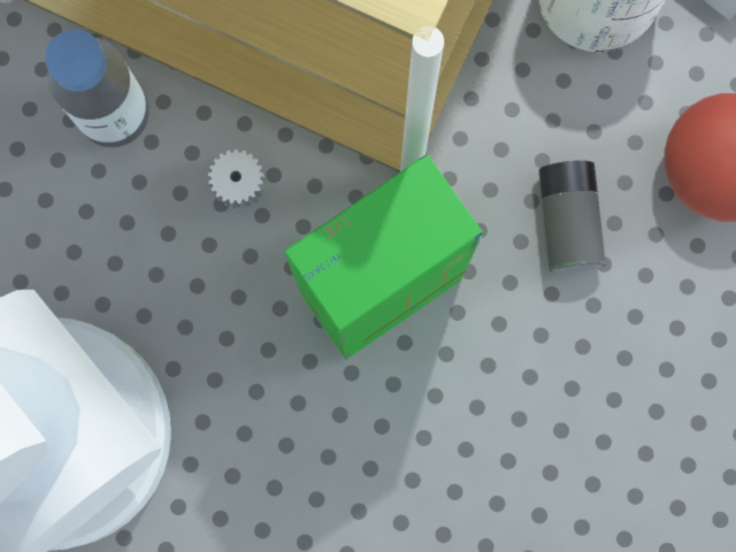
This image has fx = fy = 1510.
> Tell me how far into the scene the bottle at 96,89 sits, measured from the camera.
Approximately 809mm
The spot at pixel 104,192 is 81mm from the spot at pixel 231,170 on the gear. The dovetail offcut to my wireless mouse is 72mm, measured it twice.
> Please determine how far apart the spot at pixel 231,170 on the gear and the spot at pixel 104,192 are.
81mm
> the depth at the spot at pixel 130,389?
Approximately 861mm
